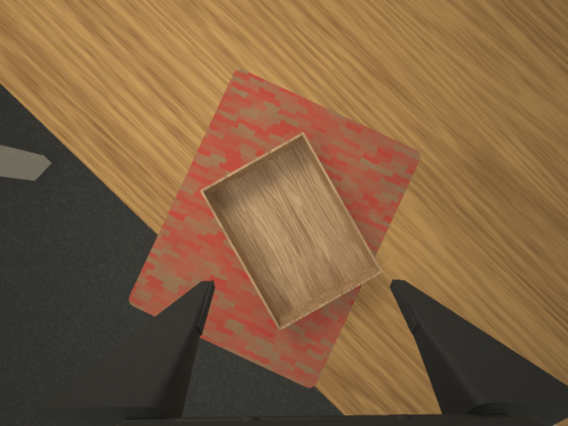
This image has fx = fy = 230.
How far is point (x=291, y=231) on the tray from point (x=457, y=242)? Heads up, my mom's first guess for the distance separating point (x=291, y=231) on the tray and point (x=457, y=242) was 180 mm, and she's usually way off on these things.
264 mm

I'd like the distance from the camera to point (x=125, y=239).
1291 mm

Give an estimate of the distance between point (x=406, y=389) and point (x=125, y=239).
1414 mm

